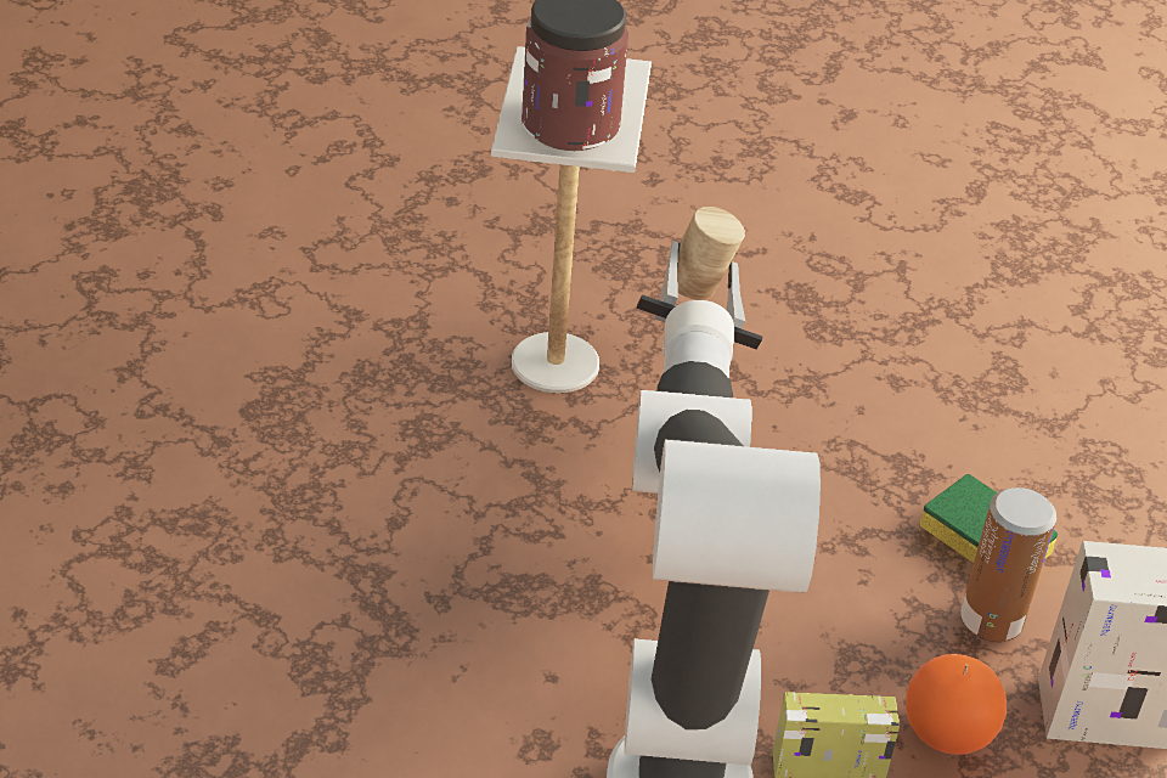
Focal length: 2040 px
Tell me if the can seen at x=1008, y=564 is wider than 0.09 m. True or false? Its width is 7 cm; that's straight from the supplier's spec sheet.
False.
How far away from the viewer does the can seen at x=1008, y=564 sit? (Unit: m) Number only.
2.25
